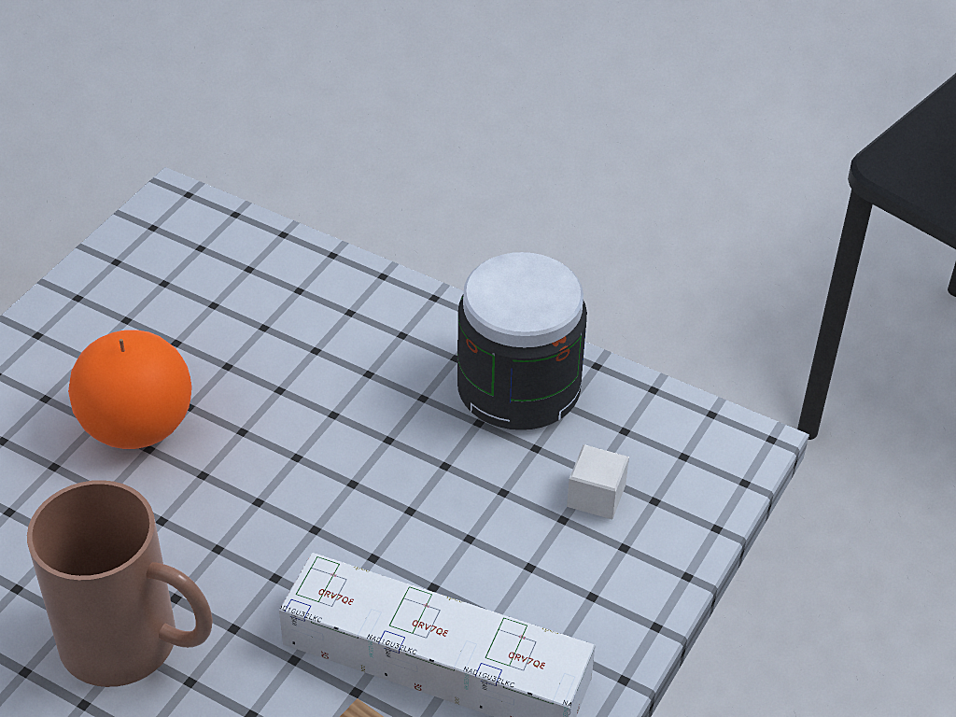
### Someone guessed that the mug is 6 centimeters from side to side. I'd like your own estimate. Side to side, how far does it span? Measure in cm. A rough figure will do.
~8 centimeters

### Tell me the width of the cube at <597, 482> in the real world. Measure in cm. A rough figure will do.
~4 centimeters

